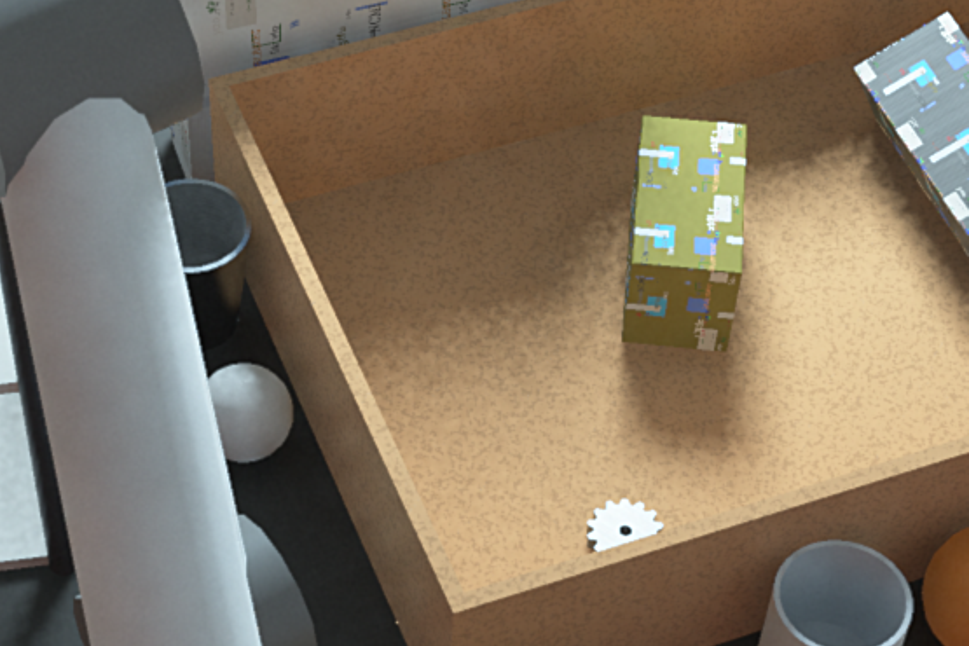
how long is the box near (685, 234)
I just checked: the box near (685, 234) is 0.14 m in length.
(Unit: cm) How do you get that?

Real size ≈ 14.0 cm (your figure)
Answer: 14.0 cm
